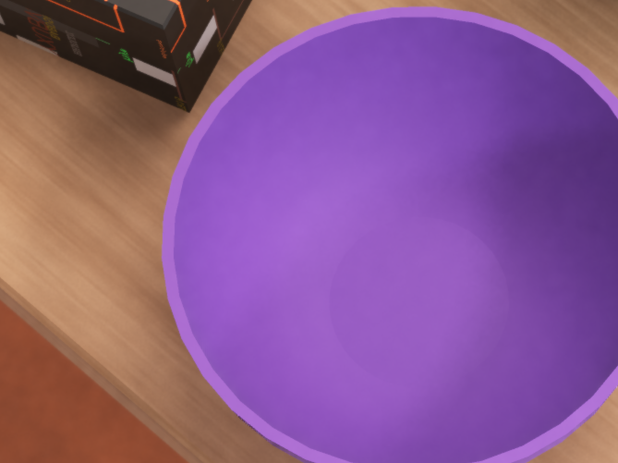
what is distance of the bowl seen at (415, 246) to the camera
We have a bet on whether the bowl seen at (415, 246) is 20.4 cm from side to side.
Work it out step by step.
Physical span ≈ 13.0 cm
Edges: (241, 419), (590, 70)
Span in the image = √((590 - 241)² + (419 - 70)²) = 494 px
Focal length ≈ 2040 px
Distance = focal length · physical span / span in the image = 2040 · 13.0 / 494 = 53.7 cm
